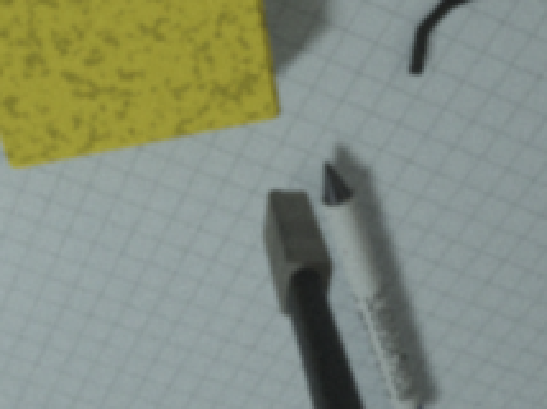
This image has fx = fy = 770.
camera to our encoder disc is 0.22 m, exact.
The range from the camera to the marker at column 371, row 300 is 0.304 m.
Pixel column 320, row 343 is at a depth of 0.128 m.
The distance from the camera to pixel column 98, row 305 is 0.306 m.
